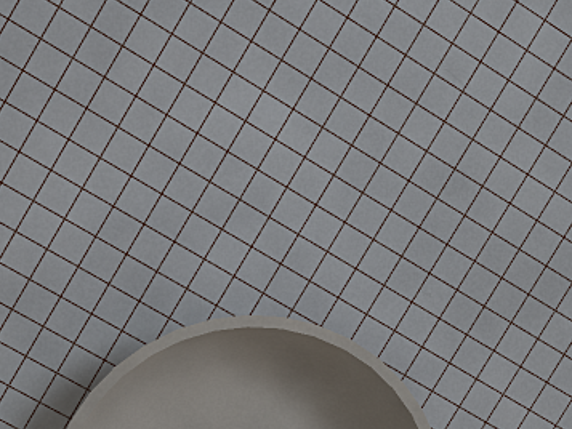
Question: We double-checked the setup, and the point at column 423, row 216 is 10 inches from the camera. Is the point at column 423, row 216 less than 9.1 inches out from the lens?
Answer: No

